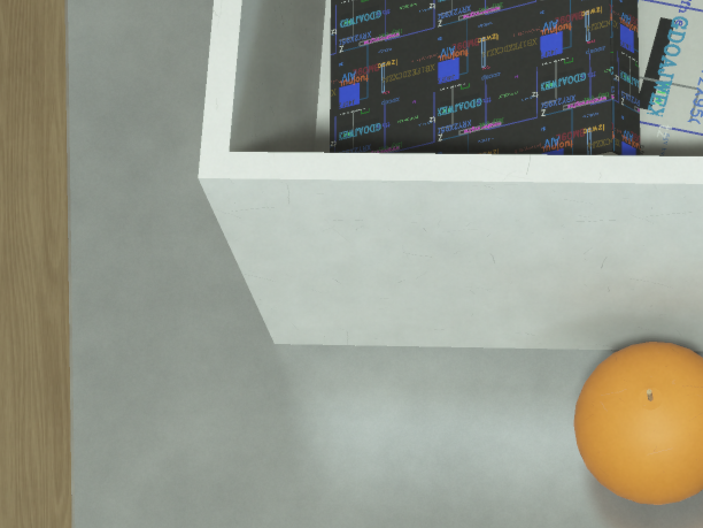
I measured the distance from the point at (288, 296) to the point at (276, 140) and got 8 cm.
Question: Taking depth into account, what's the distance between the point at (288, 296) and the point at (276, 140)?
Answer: 8 cm

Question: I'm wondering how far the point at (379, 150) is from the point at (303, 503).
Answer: Approx. 20 cm

